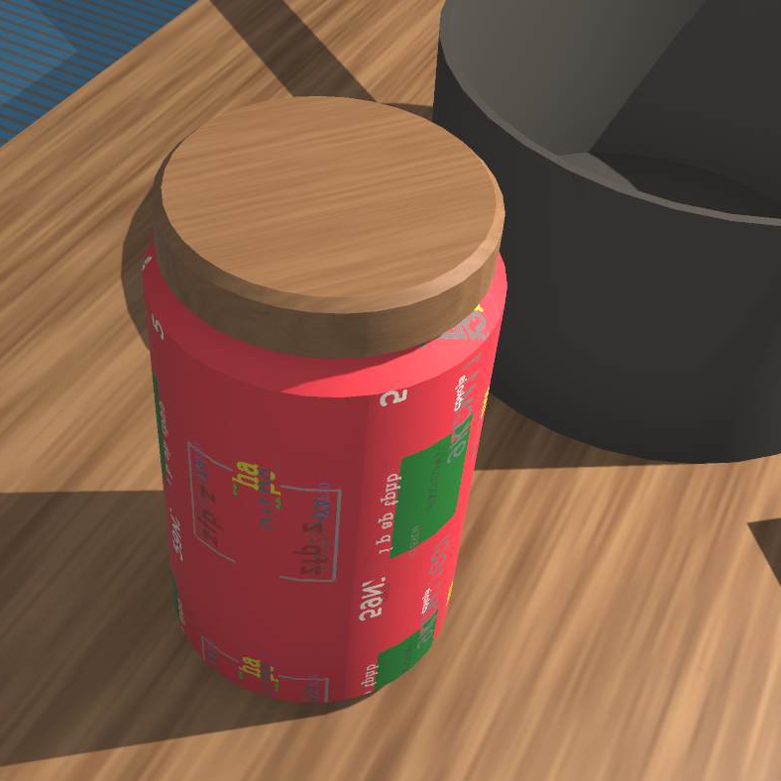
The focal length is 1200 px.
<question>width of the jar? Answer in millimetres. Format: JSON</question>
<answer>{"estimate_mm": 69}</answer>
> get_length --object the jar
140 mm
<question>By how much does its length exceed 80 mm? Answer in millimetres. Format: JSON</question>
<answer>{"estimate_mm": 60}</answer>
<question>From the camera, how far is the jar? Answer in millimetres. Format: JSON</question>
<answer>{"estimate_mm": 212}</answer>
